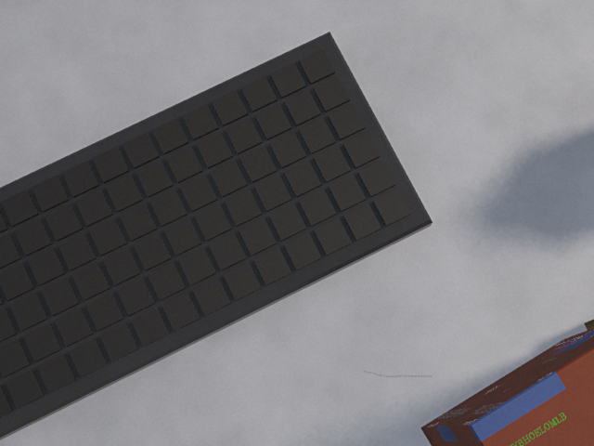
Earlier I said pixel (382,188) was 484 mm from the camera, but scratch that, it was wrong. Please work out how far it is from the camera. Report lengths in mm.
575 mm

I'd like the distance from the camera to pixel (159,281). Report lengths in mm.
564 mm

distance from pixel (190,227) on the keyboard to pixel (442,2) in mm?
208 mm

